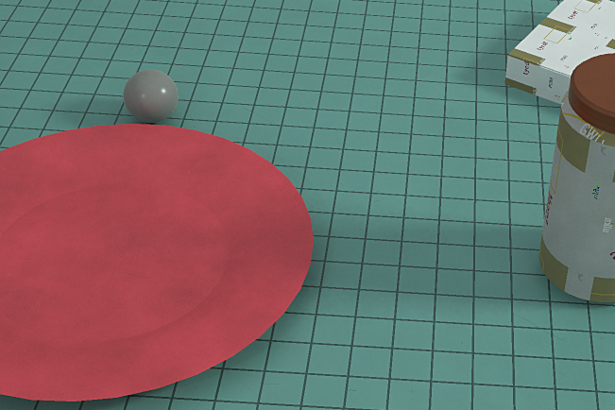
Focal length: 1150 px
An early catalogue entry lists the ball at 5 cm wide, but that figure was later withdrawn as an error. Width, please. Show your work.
Distance ≈ 83.8 cm
Edges: (131, 76), (169, 115)
Size in the image = √((169 − 131)² + (115 − 76)²) = 54 px
True size = distance × size in the image / focal length = 83.8 × 54 / 1150 = 3.9 cm
